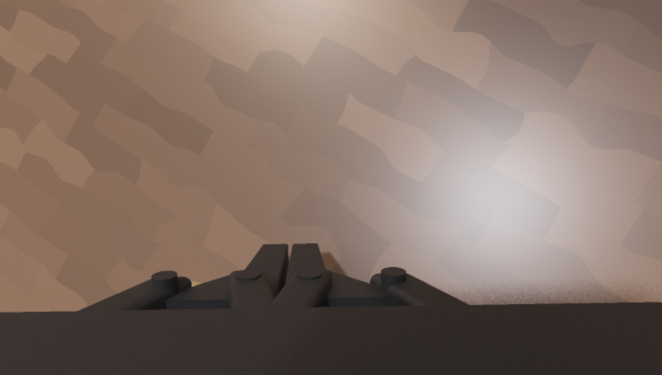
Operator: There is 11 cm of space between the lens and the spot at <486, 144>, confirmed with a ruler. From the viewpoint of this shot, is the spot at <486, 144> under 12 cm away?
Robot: yes
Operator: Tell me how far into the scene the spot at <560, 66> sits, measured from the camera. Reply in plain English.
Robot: The depth at the spot at <560, 66> is 10.8 cm.
